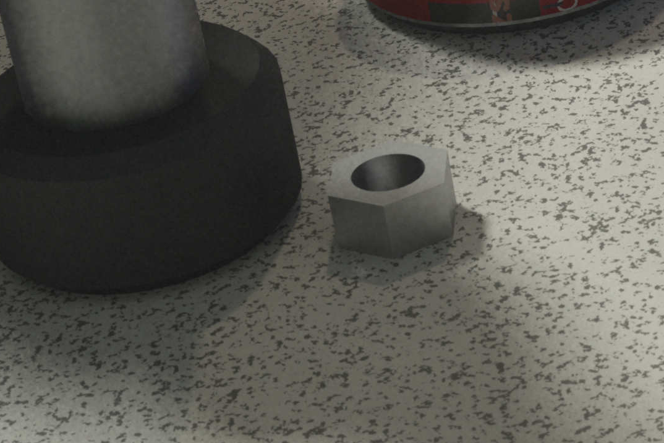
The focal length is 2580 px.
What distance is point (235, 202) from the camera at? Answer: 56 centimetres.
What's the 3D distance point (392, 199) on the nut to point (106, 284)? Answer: 7 centimetres.
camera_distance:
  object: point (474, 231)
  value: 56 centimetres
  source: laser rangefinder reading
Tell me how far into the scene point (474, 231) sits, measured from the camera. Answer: 56 centimetres.
